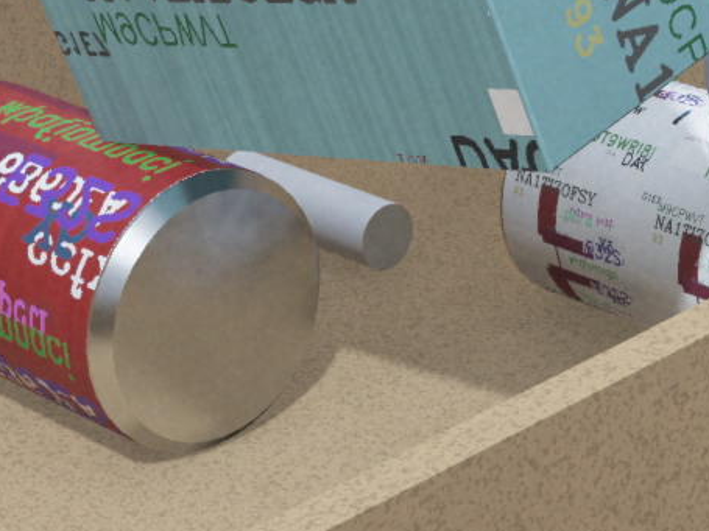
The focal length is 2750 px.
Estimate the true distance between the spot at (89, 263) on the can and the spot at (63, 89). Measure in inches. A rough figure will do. 8
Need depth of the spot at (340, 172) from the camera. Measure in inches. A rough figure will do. 34
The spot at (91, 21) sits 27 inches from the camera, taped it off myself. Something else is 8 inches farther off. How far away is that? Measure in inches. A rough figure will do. 35
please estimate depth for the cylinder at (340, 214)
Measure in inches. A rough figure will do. 32
